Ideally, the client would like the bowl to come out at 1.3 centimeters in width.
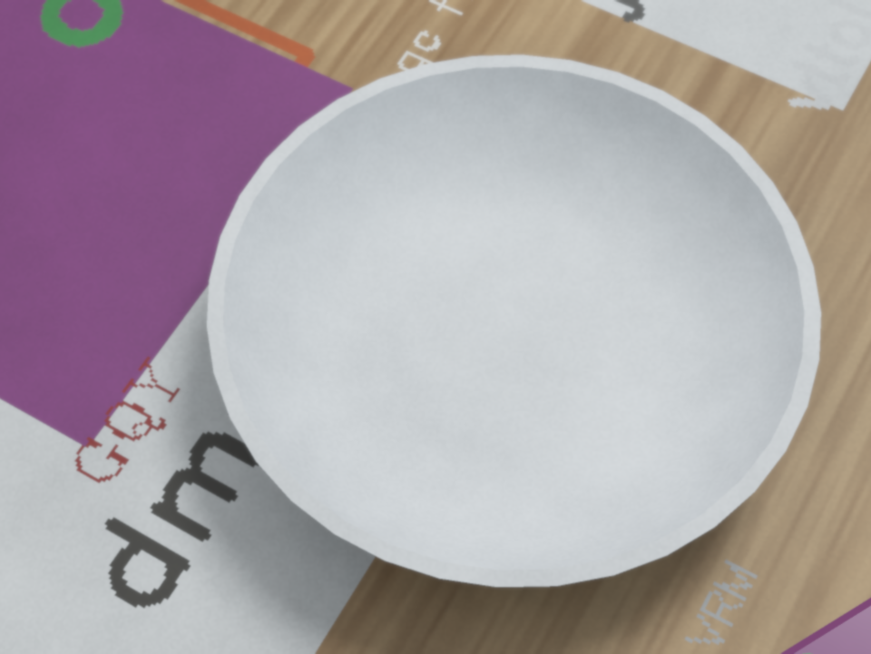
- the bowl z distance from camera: 31 centimeters
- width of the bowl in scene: 11.2 centimeters
